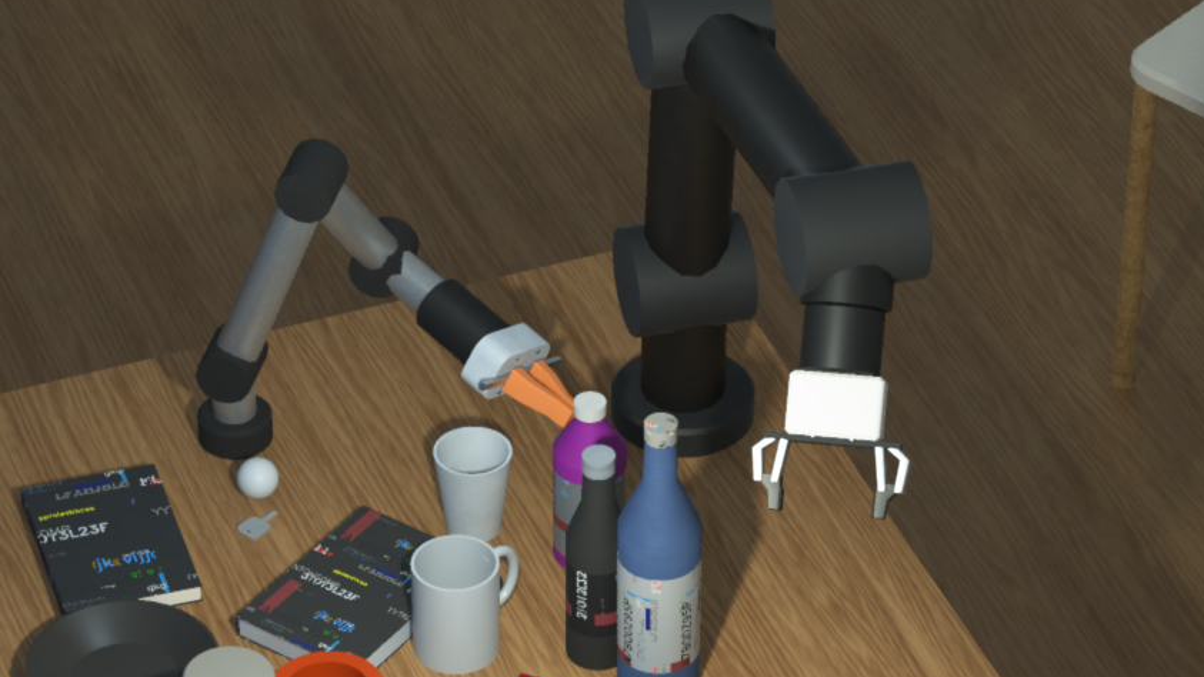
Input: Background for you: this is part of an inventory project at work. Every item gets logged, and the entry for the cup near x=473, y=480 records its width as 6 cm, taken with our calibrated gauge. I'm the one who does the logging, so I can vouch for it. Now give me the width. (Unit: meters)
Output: 0.06 metres
